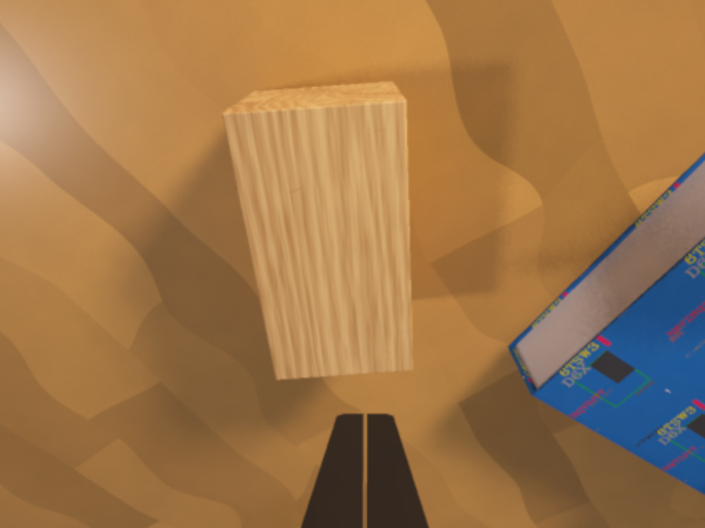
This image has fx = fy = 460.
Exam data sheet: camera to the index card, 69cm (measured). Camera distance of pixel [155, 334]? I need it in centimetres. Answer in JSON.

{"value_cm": 20}

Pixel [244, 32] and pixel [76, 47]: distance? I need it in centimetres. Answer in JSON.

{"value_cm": 5}

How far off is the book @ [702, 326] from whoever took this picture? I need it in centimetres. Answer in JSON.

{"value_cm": 16}

